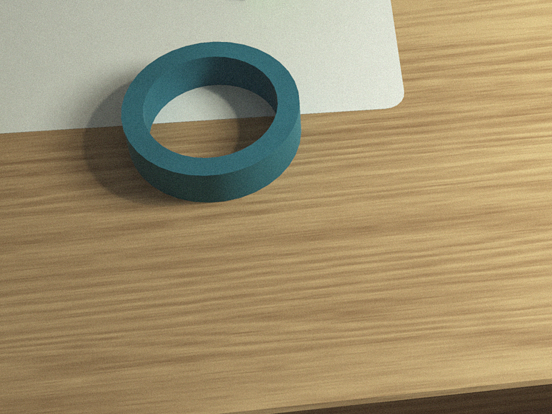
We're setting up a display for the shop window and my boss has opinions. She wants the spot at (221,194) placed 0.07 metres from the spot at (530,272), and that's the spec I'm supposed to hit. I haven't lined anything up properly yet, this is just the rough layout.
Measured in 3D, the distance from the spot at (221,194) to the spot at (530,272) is 0.17 metres.
